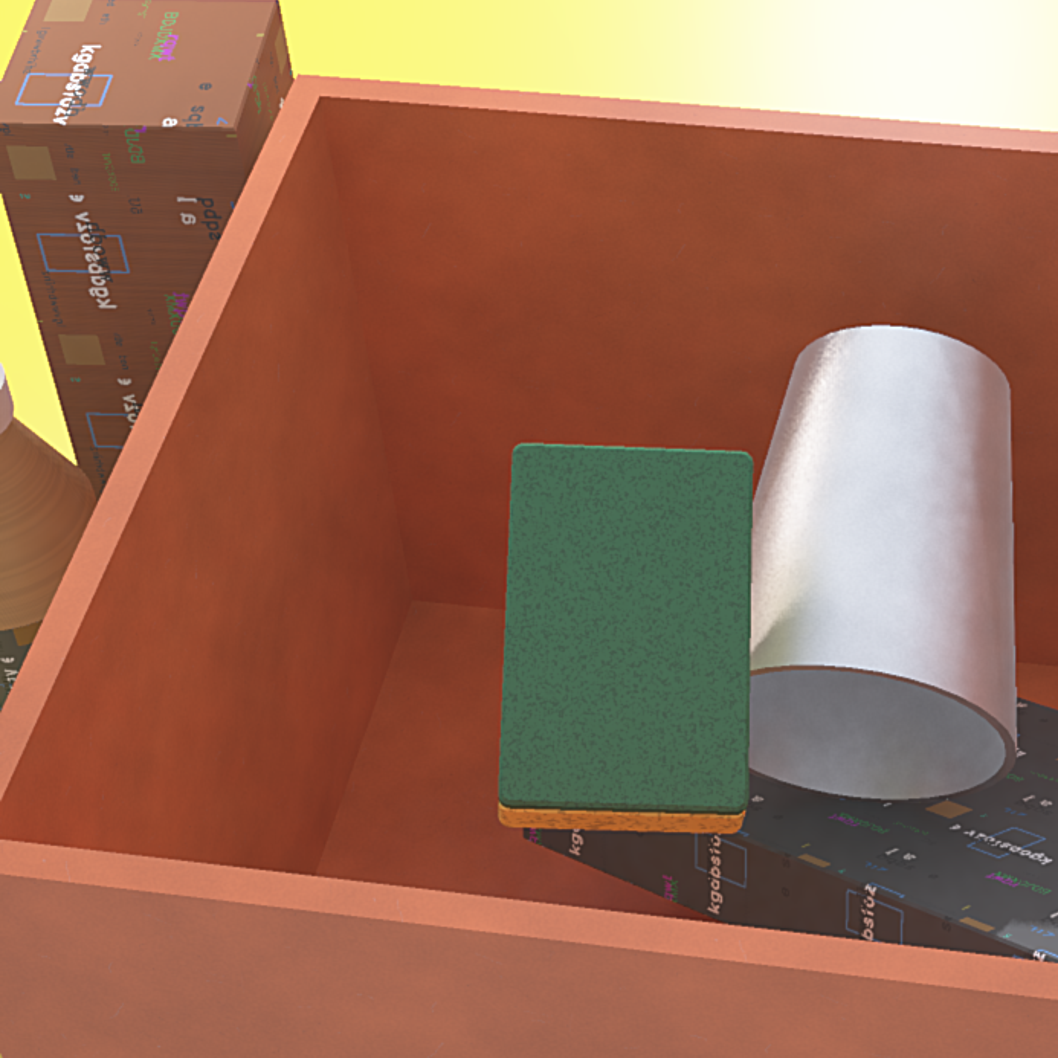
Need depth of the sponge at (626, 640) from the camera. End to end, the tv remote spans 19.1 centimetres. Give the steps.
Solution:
True span ≈ 9.8 cm
Opposite edges: (621, 829), (636, 448)
Span in the image = √((636 - 621)² + (829 - 448)²) = 381 px
Focal length ≈ 3100 px
Distance from the camera = focal length · true span / span in the image = 3100 · 9.8 / 381 = 79.7 cm
